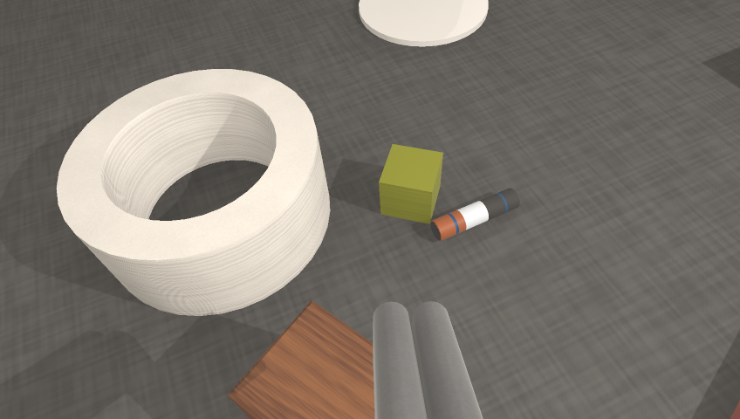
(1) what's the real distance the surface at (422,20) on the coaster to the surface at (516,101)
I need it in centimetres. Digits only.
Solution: 9.5
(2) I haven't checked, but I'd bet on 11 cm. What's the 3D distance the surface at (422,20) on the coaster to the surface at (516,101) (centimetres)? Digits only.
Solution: 9.5
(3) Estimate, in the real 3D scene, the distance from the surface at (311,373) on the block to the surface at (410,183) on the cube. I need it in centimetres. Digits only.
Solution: 10.3
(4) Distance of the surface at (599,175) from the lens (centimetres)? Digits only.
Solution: 26
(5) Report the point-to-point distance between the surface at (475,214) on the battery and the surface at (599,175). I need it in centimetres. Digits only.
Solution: 7.5
